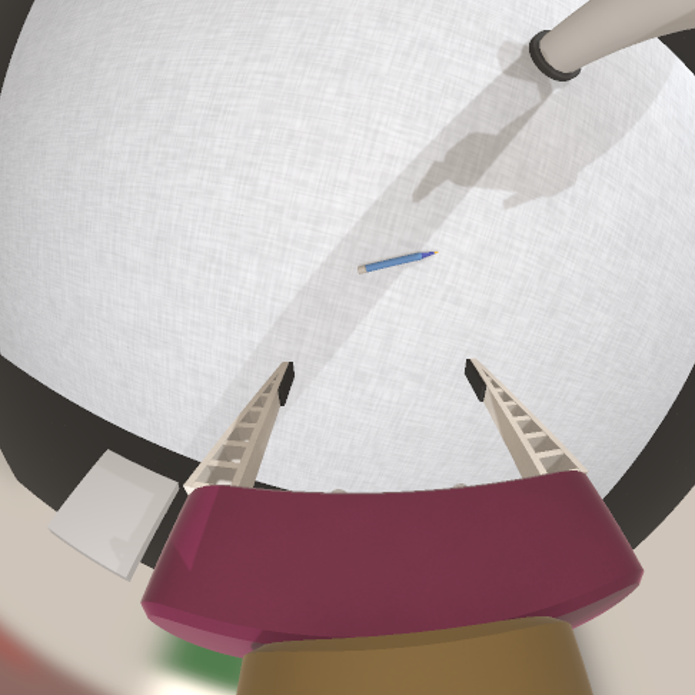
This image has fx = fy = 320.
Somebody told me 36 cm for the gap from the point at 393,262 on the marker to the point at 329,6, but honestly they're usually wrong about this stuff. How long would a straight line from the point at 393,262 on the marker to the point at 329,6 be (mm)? 417
